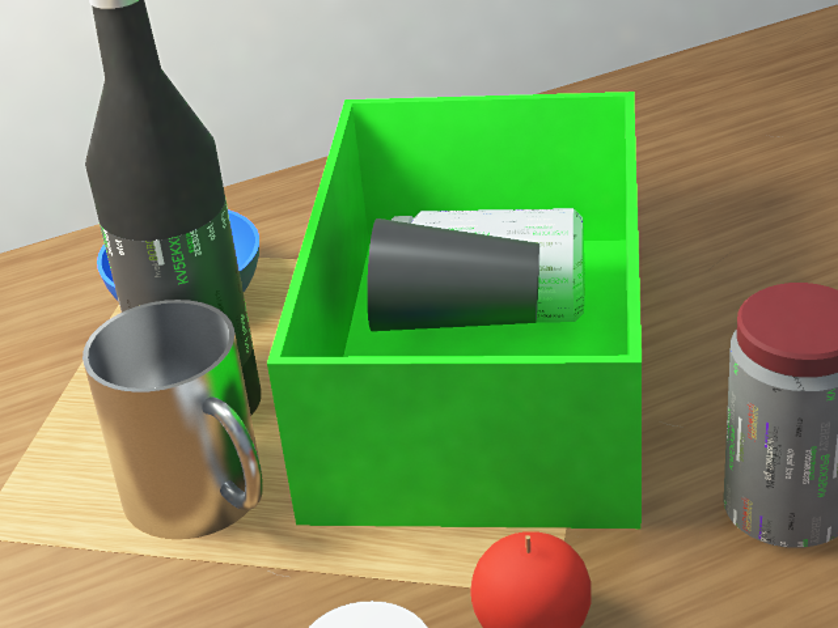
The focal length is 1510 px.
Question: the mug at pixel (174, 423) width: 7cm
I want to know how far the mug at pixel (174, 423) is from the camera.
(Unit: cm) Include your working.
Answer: Real size = 7.0 cm (from the question)
Opposite edges: (103, 437), (248, 401)
Size in the image = sqrt((248 - 103)**2 + (437 - 401)**2) = 149 px
Distance from the camera = focal length * real size / size in the image = 1510 * 7.0 / 149 = 70.9 cm
